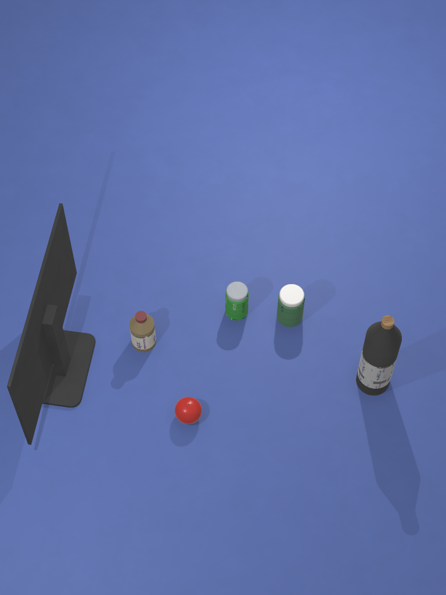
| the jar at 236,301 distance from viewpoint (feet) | 9.5 |
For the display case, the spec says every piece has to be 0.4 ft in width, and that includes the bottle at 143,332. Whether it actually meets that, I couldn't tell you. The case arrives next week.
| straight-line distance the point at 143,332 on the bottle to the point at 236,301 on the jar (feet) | 0.9 |
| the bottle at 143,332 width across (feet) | 0.2 |
